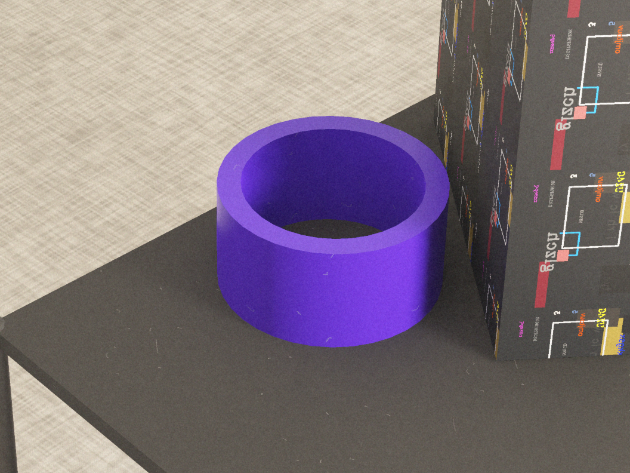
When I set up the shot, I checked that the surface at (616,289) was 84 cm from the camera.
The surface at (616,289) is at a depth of 84 cm.
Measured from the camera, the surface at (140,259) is 90.4 cm away.
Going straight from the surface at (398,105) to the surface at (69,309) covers 71.2 cm.
